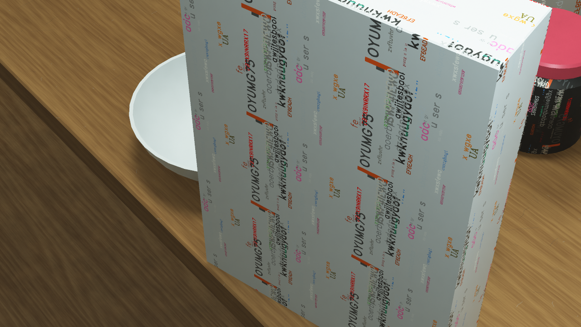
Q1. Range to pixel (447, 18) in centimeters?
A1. 46.2 cm

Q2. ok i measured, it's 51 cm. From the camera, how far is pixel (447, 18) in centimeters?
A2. 51 cm

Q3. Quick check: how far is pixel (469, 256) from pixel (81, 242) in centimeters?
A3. 159.5 cm

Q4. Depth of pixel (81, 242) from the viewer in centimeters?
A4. 209.1 cm

